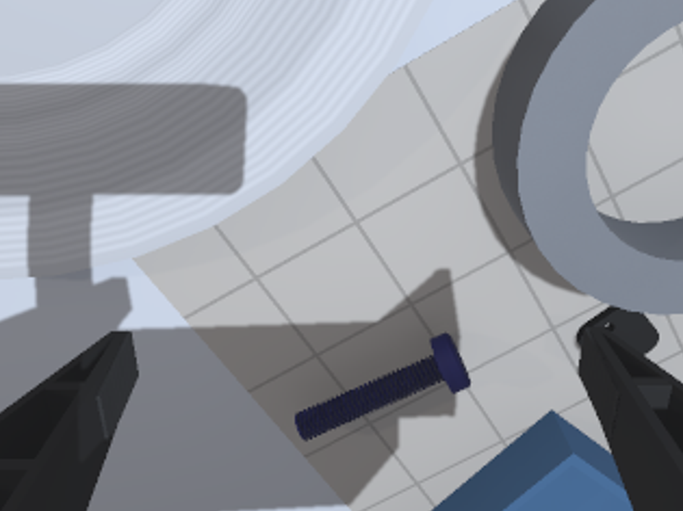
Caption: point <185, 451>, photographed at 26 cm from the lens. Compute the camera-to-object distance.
26 cm
